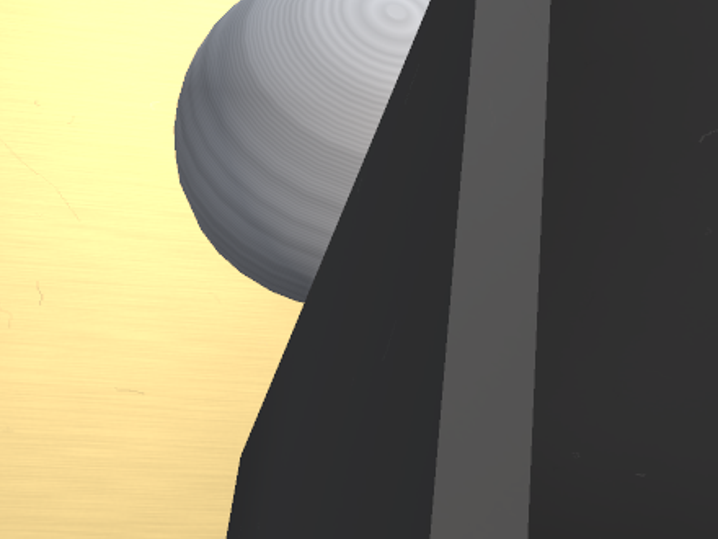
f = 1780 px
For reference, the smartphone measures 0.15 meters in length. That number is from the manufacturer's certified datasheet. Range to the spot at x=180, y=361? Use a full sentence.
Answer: Measured from the camera, the spot at x=180, y=361 is 0.291 meters away.
